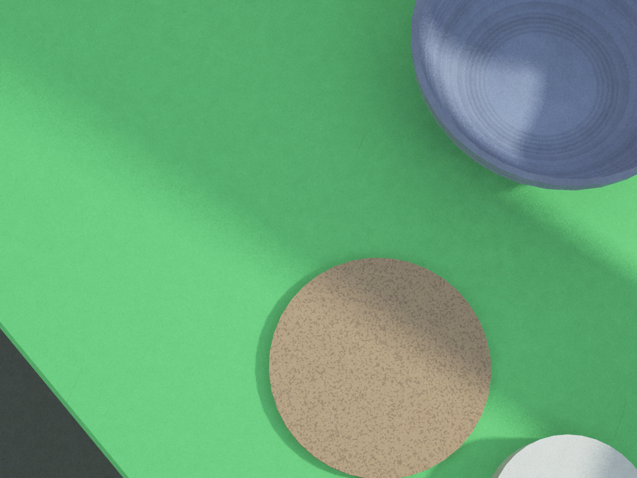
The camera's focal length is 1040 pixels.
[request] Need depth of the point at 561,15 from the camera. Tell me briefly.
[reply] Measured from the camera, the point at 561,15 is 50.7 cm away.
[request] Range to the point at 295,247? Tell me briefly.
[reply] The z-distance from the camera to the point at 295,247 is 47.8 cm.
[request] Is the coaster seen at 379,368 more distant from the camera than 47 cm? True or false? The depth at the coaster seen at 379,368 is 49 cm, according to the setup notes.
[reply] True.
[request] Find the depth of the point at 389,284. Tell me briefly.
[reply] The point at 389,284 is at a depth of 50.1 cm.
